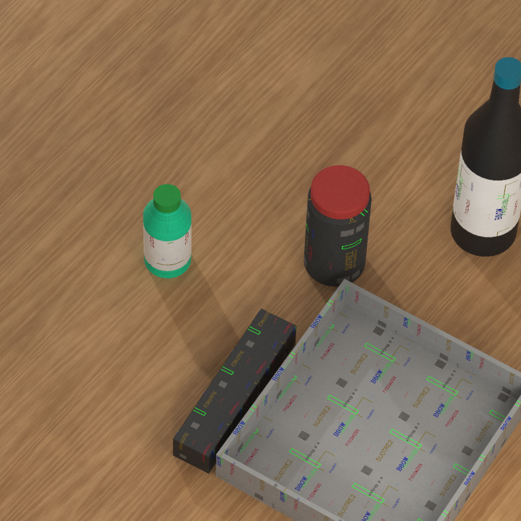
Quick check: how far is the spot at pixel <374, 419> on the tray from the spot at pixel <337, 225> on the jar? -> I get 0.21 metres.
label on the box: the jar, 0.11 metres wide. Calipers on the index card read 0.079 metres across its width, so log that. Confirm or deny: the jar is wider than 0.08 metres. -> yes
